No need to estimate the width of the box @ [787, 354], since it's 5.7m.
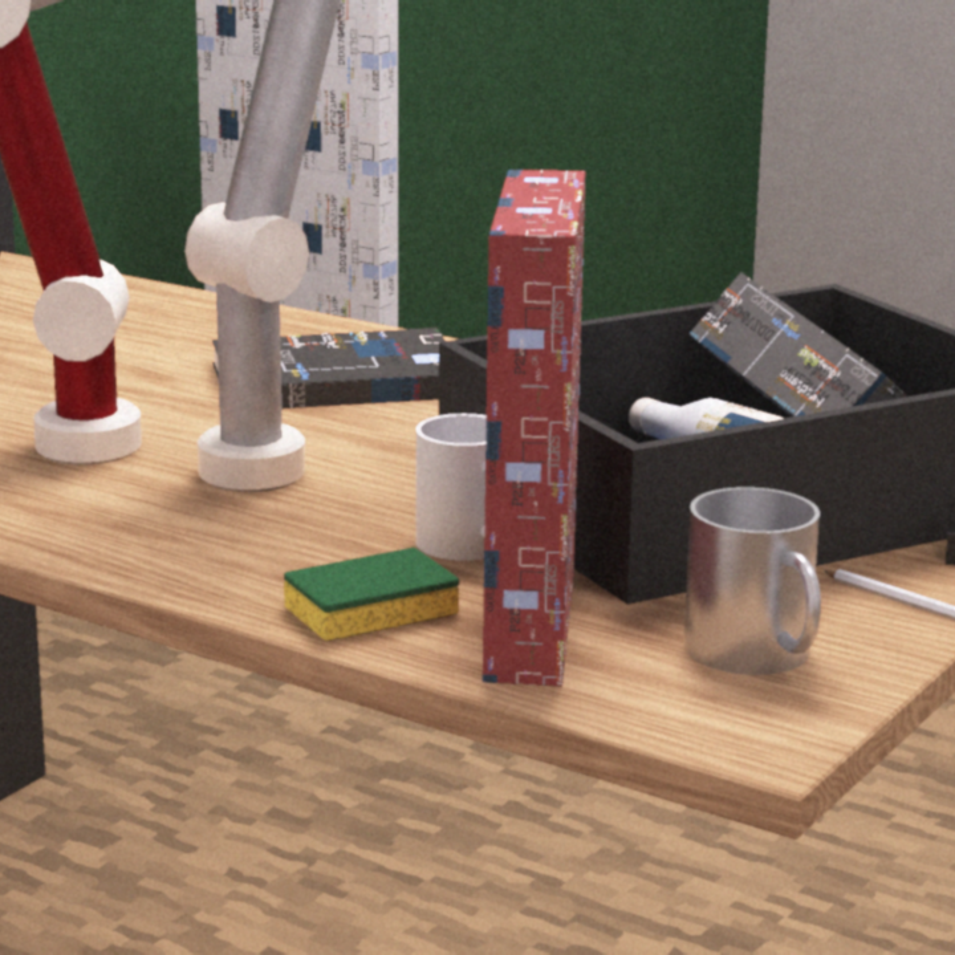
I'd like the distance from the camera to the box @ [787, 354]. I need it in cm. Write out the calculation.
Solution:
5.7m can't be right, so I'll go by the picture.
Real size ≈ 7.0 cm
Opposite edges: (772, 400), (822, 330)
Apparent size = √((822 − 772)² + (400 − 330)²) = 86 px
Focal length ≈ 2270 px
Depth = focal length × real size / apparent size = 2270 × 7.0 / 86 = 184.8 cm
